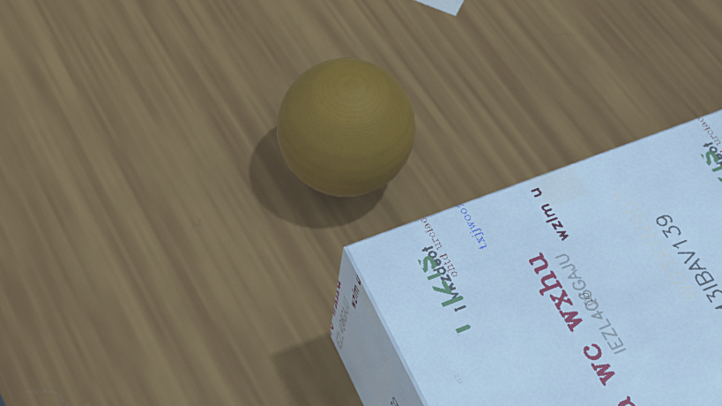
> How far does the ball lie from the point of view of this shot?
341 millimetres
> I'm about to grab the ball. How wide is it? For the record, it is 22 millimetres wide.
22 millimetres
